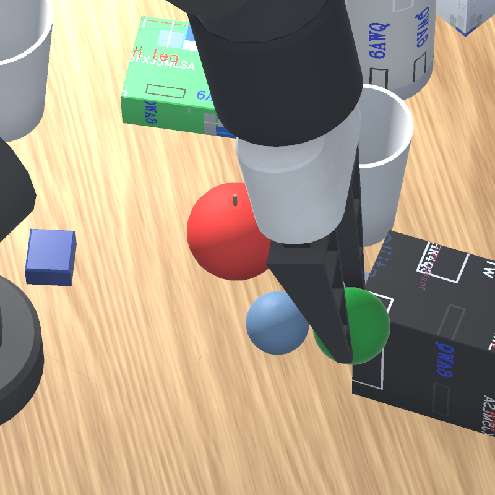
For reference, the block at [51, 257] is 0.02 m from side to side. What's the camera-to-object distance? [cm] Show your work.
True span ≈ 2.0 cm, as given
Opposite edges: (26, 256), (74, 258)
Span in the image = √((74 - 26)² + (258 - 256)²) = 48 px
Focal length ≈ 3320 px
Distance from the camera = focal length · true span / span in the image = 3320 · 2.0 / 48 = 138.3 cm
